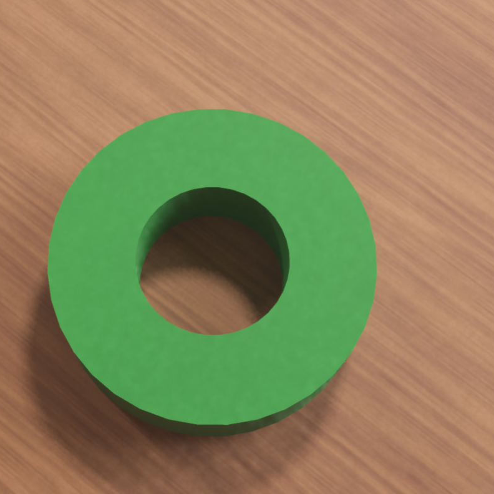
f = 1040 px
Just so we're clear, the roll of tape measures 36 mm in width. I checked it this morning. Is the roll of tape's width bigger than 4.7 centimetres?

No.

